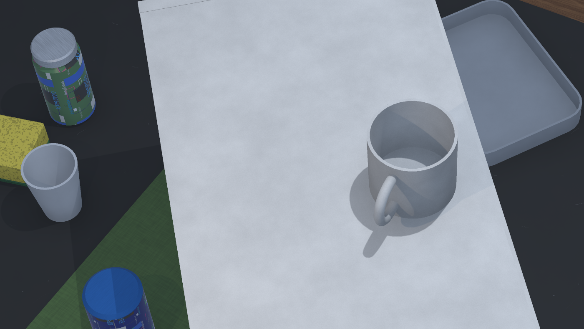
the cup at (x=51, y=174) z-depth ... 1.8 metres
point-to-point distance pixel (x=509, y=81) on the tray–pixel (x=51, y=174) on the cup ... 0.59 metres
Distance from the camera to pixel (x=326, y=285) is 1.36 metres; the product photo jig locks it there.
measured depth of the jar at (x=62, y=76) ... 1.8 metres
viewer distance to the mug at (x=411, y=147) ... 1.44 metres
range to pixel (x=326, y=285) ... 1.36 metres
